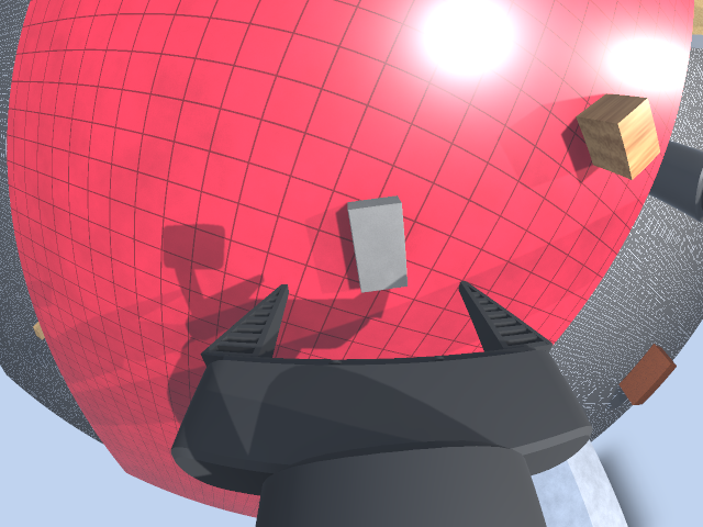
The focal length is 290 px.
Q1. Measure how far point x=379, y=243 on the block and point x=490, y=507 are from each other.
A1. Somewhere around 16.6 centimeters.

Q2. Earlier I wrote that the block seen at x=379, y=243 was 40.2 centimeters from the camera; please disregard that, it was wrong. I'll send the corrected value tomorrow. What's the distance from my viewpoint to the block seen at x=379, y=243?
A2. About 19 centimeters from the camera.

